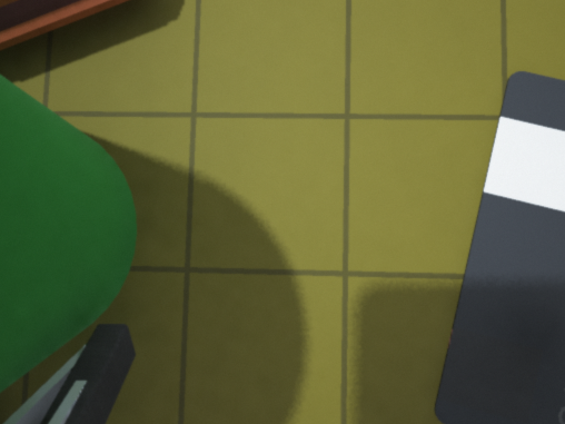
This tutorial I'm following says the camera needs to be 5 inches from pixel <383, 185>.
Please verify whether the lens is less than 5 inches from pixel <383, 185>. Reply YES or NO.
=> YES
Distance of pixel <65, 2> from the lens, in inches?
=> 3.8 inches
